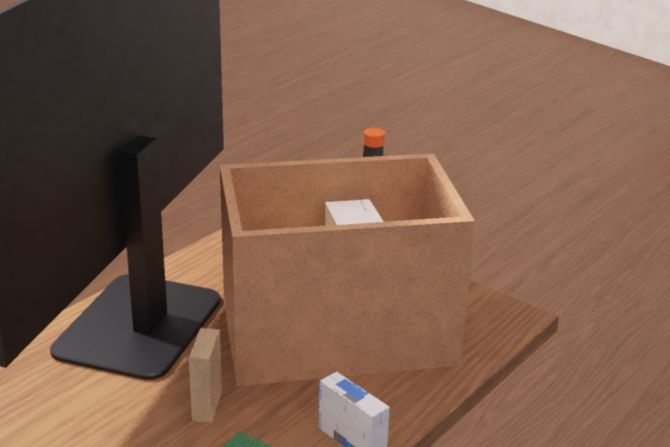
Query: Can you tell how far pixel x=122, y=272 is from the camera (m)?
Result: roughly 2.953 meters
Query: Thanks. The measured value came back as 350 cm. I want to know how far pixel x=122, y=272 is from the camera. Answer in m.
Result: 3.5 meters
